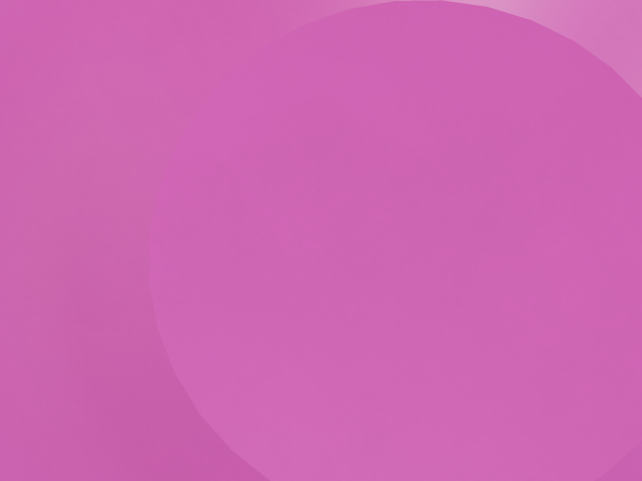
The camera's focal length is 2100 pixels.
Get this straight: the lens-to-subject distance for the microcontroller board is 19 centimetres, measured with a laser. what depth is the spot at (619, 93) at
About 39.4 centimetres.

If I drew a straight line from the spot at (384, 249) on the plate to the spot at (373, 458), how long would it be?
About 3.9 centimetres.

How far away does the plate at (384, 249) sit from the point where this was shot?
About 38.3 centimetres.

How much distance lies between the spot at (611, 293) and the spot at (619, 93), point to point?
About 4 centimetres.

